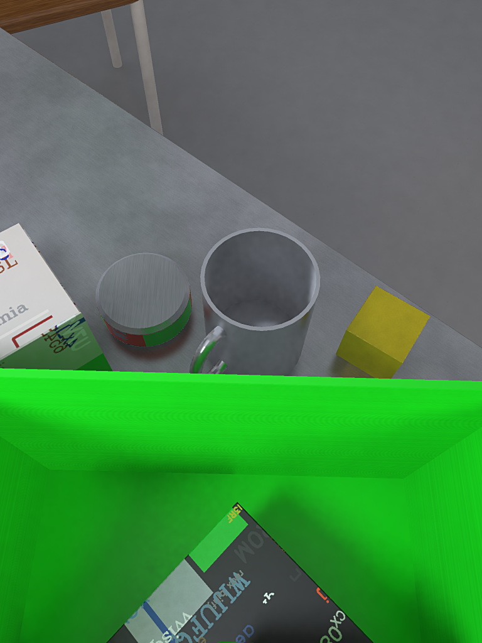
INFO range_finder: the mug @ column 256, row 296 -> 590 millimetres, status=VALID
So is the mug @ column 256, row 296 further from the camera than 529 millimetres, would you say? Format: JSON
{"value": true}

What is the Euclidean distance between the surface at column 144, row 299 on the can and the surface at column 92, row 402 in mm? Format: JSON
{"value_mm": 239}

